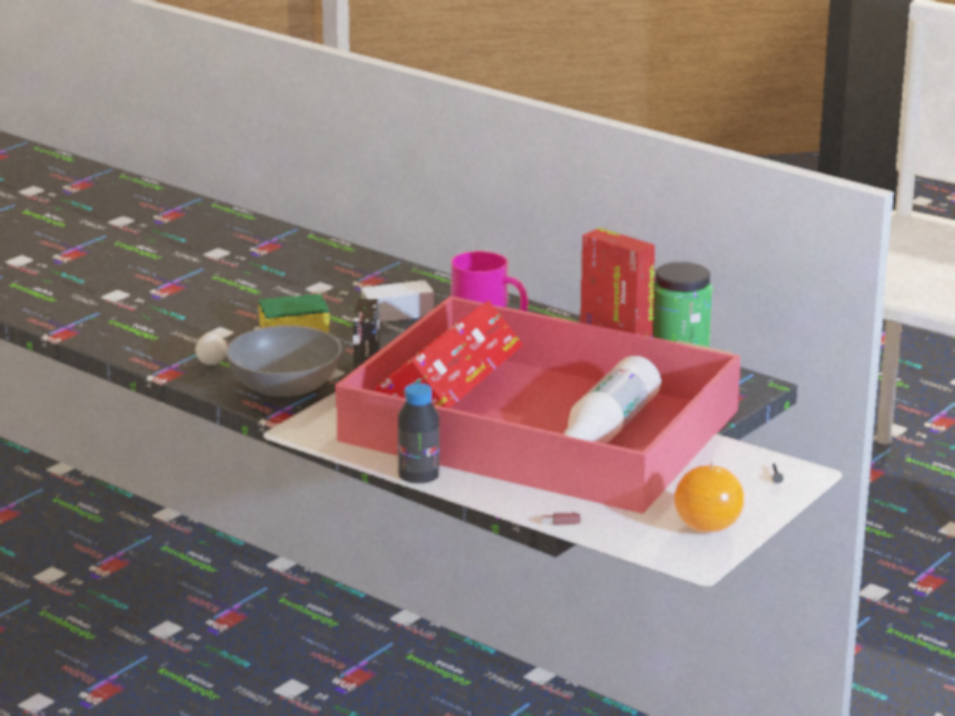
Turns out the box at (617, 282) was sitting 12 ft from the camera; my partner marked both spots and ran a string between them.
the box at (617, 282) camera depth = 12 ft.
